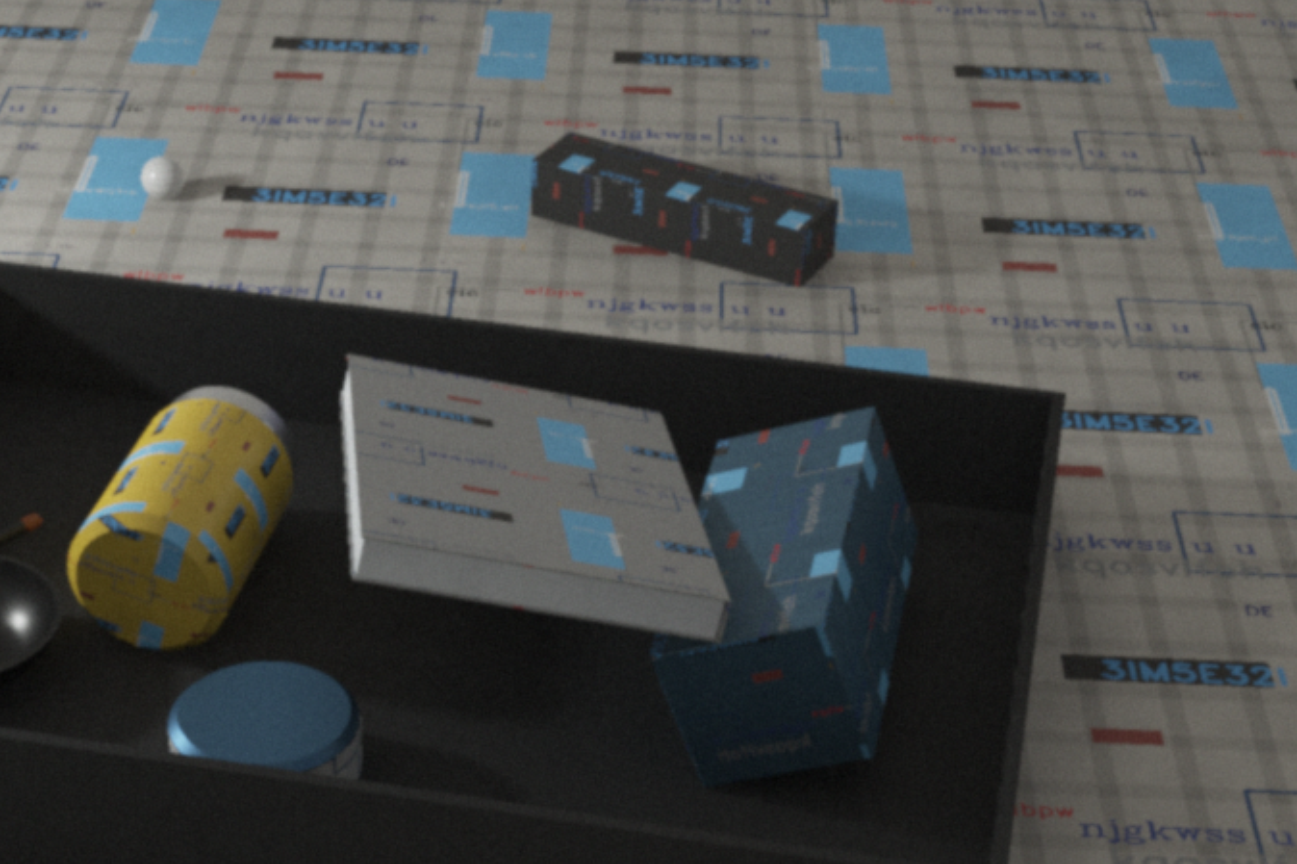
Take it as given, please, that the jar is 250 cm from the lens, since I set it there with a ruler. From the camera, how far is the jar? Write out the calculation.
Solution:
Depth = 250.0 cm (from the question)
Answer: 250.0 cm
